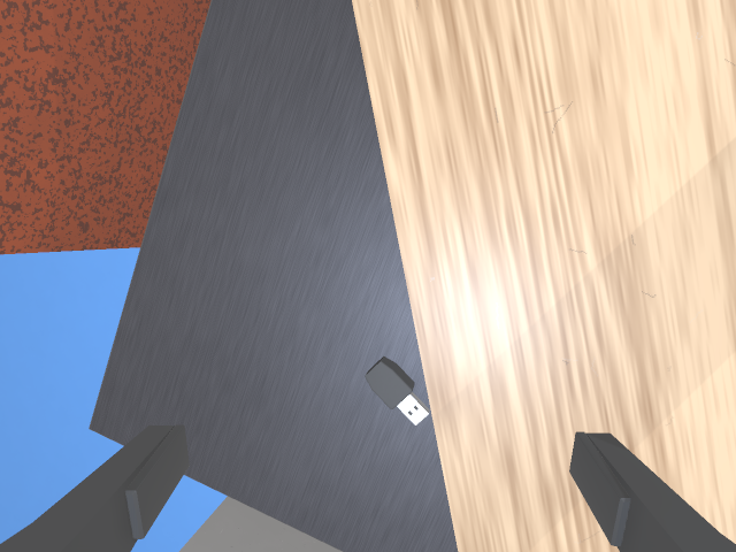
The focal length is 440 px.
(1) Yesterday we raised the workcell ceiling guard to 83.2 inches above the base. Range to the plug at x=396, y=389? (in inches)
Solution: 7.2
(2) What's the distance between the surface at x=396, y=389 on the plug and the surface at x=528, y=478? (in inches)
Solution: 2.8
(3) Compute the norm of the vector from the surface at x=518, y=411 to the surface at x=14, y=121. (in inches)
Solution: 18.3
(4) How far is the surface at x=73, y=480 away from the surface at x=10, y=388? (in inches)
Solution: 11.7
